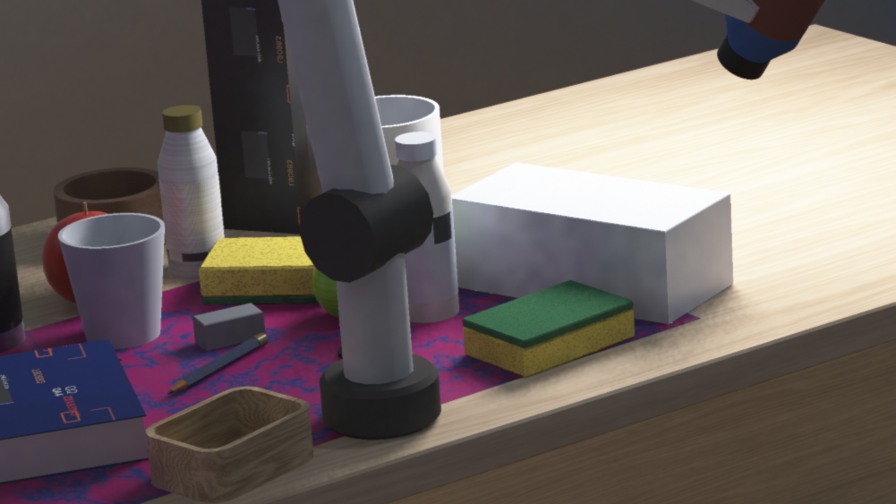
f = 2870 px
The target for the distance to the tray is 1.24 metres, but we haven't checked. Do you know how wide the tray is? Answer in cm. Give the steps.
Depth ≈ 187.1 cm
Opposite edges: (151, 481), (308, 408)
Size in pixels = sqrt((308 - 151)^2 + (481 - 408)^2) = 173 px
True size = depth * size in pixels / focal length = 187.1 * 173 / 2870 = 11.3 cm
